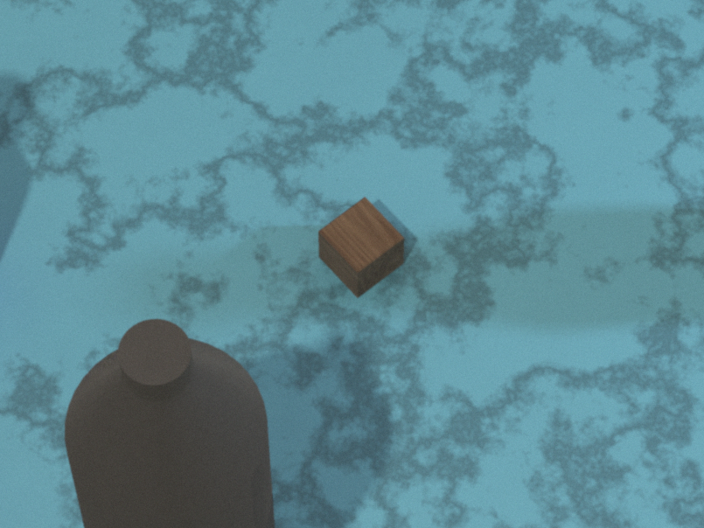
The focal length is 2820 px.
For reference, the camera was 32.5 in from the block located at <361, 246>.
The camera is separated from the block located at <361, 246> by 32.5 in.
